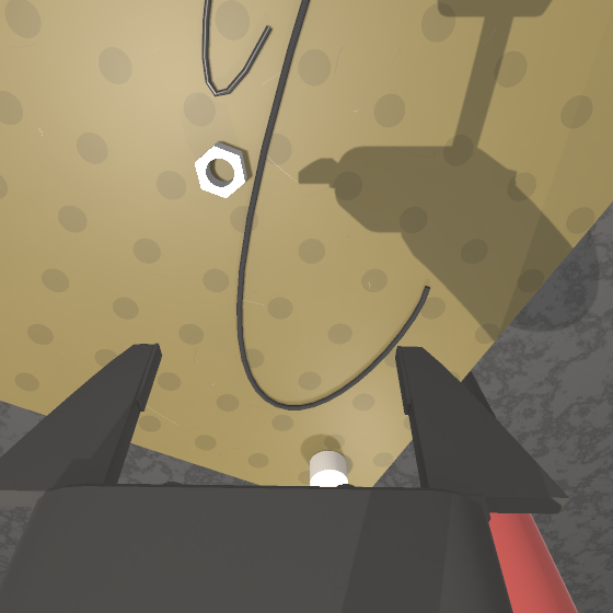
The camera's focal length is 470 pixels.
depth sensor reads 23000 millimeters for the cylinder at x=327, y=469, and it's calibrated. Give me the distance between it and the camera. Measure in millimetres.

I think there's been a mix-up: it looks like 471 millimeters, not 23000 millimeters.

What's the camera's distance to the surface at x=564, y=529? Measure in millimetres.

Somewhere near 1571 millimeters.

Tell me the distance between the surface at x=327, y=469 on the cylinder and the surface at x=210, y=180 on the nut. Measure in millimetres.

That's roughly 301 millimeters.

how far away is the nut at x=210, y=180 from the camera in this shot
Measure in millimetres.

Maybe 340 millimeters.

